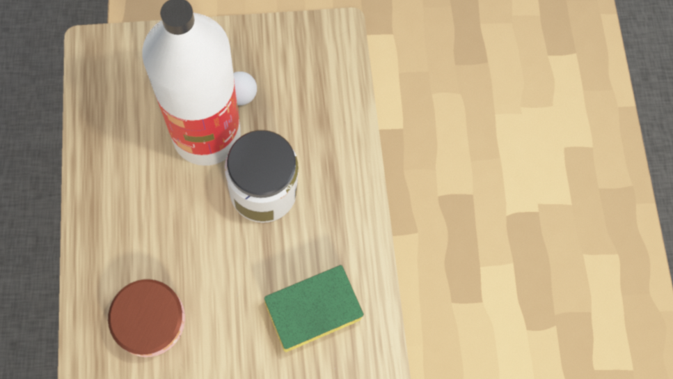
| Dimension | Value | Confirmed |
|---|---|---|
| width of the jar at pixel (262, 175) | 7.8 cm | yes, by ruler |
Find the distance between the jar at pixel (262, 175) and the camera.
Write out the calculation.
True span ≈ 7.8 cm (as stated)
Edges: (226, 175), (297, 175)
Apparent span = 297 - 226 = 71 px
Focal length ≈ 800 px
Depth = focal length × true span / apparent span = 800 × 7.8 / 71 = 87.9 cm
